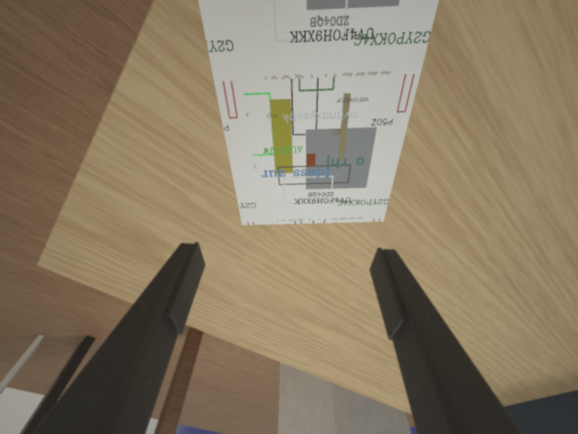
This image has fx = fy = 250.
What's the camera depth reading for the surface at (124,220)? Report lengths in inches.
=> 15 inches
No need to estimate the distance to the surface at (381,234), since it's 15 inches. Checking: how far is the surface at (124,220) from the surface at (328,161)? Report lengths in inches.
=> 12 inches
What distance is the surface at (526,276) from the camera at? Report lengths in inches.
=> 17 inches
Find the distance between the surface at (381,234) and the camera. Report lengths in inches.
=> 15 inches
